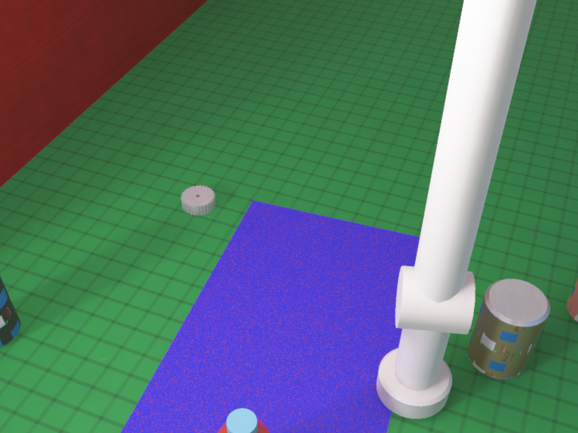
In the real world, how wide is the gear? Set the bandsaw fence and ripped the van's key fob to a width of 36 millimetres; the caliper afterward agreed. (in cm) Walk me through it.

Depth ≈ 104.1 cm
Edge pixels: (181, 202), (215, 198)
Span in the image = √((215 − 181)² + (202 − 198)²) = 34 px
Focal length ≈ 670 px
True span = depth × span in the image / focal length = 104.1 × 34 / 670 = 5.3 cm
